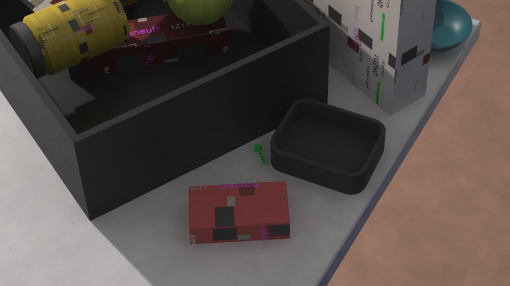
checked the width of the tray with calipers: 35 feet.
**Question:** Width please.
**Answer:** I think there's been a mix-up: it looks like 0.4 feet, not 35 feet.

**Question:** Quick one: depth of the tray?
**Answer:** about 3.9 feet

